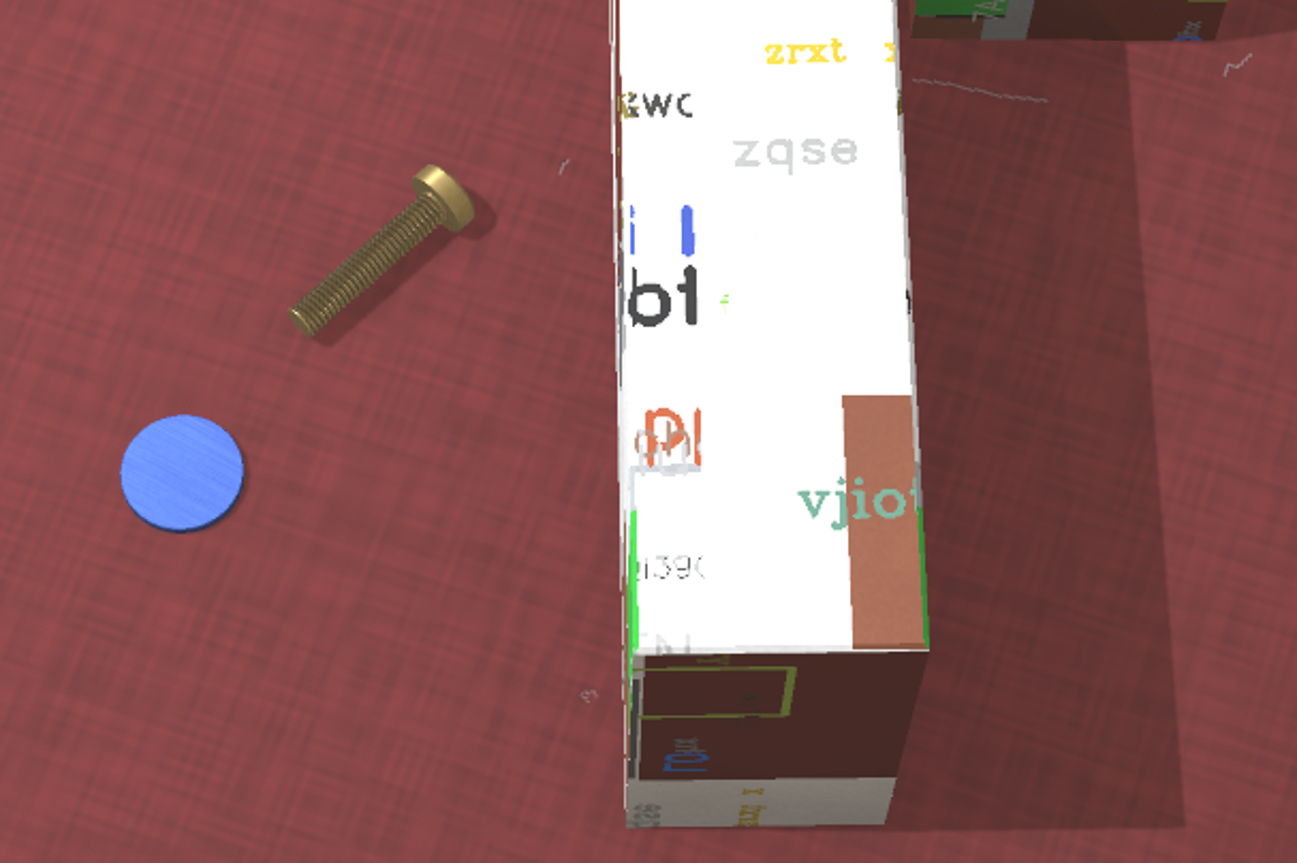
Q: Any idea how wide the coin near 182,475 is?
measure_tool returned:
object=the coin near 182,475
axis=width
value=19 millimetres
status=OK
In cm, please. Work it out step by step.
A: Real size: about 1.9 cm (as stated)
There's nothing to calculate: the width is 1.9 cm.
